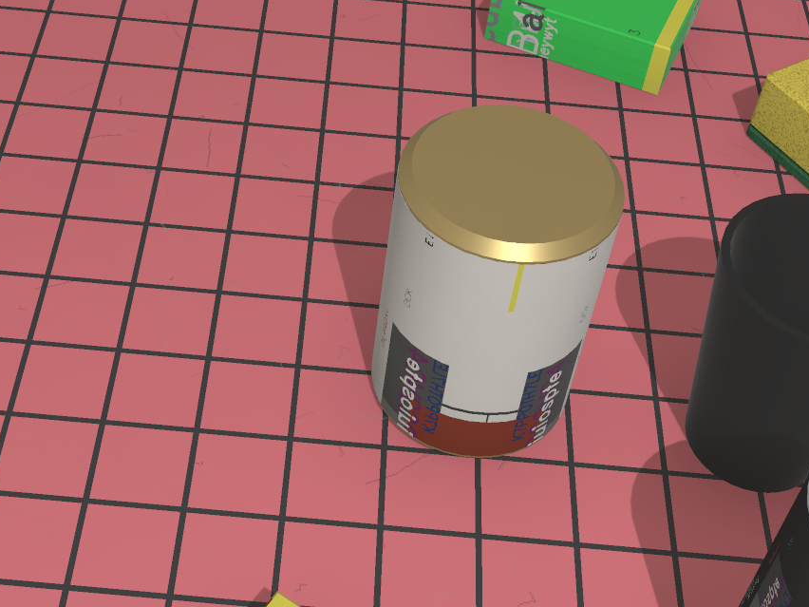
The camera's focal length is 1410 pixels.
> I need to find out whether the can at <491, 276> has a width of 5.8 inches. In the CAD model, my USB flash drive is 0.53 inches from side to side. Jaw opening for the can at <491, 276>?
The span of the can at <491, 276> from edge to edge is 2.8 inches.
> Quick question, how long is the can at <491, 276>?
Along its longest axis, the can at <491, 276> measures 5 inches.
